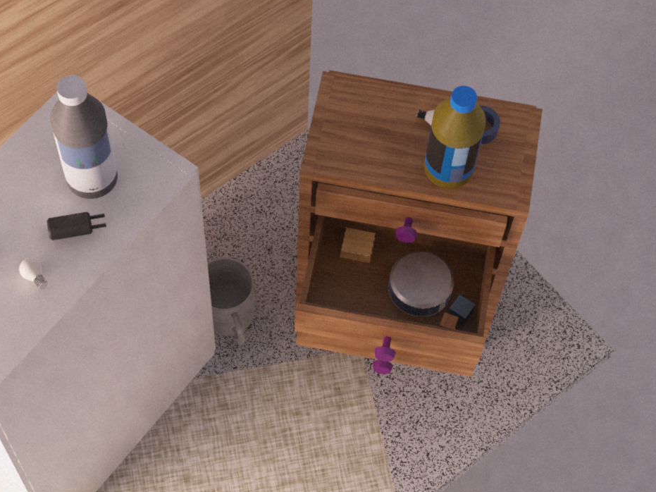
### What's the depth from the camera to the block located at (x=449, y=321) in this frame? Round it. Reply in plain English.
Along the camera's viewing axis, the block located at (x=449, y=321) is 1.8 m out.

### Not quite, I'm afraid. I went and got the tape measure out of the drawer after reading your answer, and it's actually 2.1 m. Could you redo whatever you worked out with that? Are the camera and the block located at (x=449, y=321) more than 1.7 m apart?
yes

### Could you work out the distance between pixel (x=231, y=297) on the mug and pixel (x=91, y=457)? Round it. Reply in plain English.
Measured in 3D, the distance from pixel (x=231, y=297) on the mug to pixel (x=91, y=457) is 0.4 m.

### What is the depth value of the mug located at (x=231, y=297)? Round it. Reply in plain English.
The distance between the lens and the mug located at (x=231, y=297) is 2.5 m.

